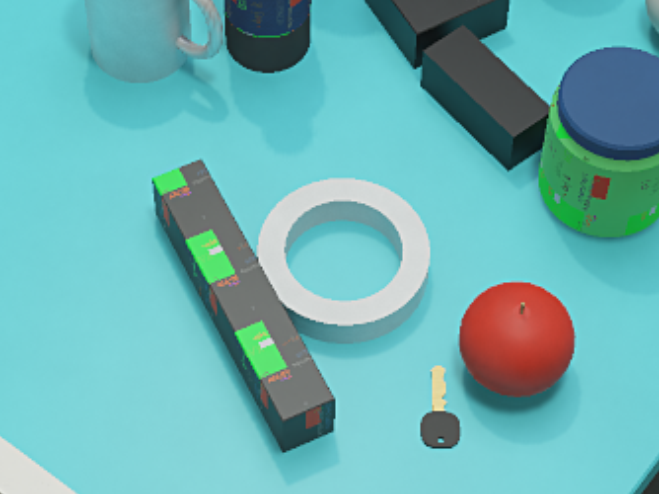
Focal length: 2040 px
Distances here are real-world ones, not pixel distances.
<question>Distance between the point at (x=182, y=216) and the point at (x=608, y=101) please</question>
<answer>Approx. 28 centimeters</answer>
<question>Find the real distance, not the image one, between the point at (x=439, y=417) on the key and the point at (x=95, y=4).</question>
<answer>Approx. 36 centimeters</answer>
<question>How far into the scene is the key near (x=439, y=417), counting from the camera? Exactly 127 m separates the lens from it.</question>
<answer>About 127 centimeters, going by the photo. Is 127 m a typo?</answer>
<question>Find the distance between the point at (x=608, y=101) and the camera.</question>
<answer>Approx. 128 centimeters</answer>
